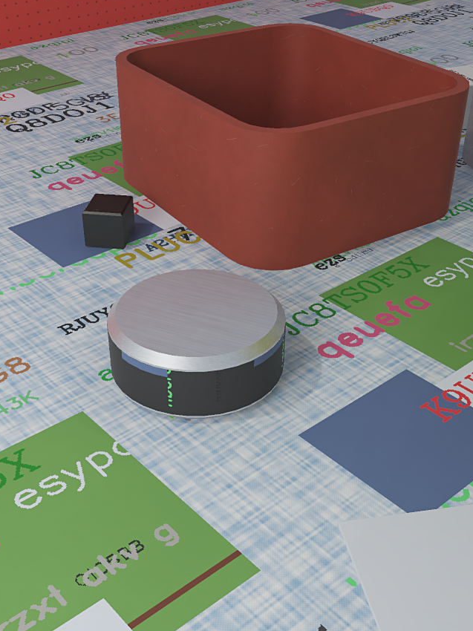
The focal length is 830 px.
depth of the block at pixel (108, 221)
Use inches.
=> Approximately 19.8 inches.
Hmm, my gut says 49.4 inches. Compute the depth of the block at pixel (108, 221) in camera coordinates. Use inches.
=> The depth is 19.8 inches.
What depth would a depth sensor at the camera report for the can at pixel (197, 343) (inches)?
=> Approximately 14.5 inches.
